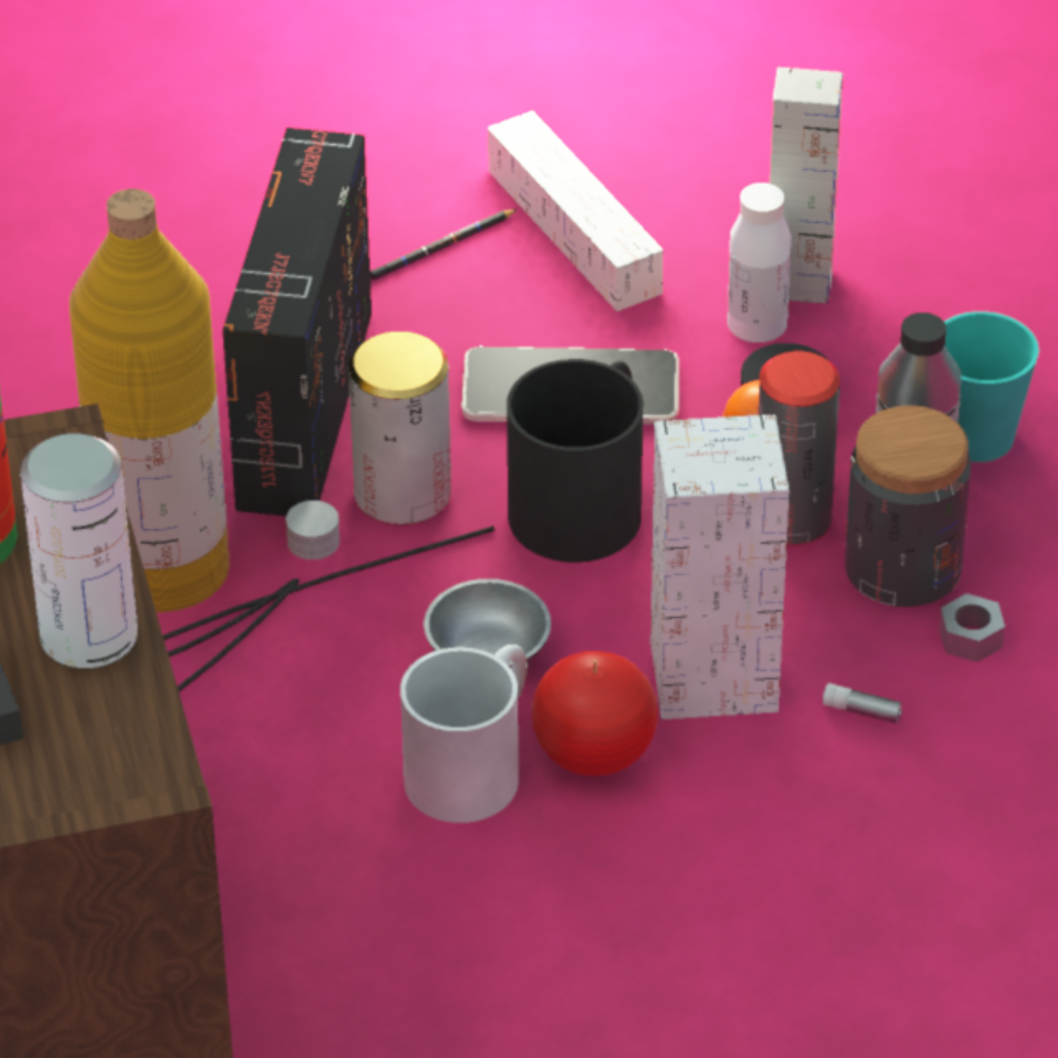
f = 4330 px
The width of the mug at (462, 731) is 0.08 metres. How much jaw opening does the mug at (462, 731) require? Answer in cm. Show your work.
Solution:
Real size = 8.0 cm, as given
So the width is 8.0 cm.
